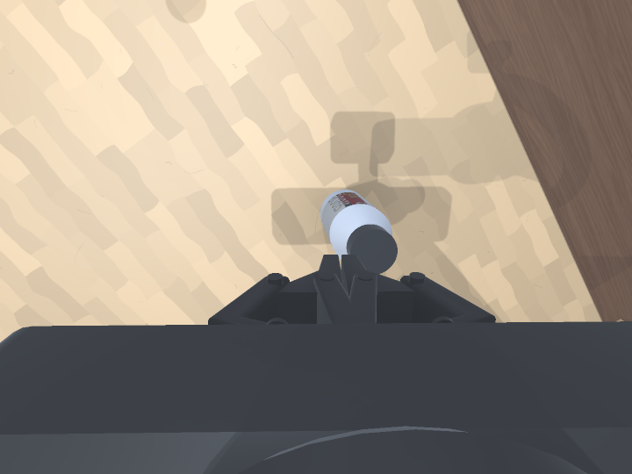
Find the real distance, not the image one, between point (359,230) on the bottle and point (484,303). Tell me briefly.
That's roughly 22cm.
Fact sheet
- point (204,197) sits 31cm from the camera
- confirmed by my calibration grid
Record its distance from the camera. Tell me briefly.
31cm from the camera.
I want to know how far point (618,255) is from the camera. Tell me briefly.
That's 145cm.
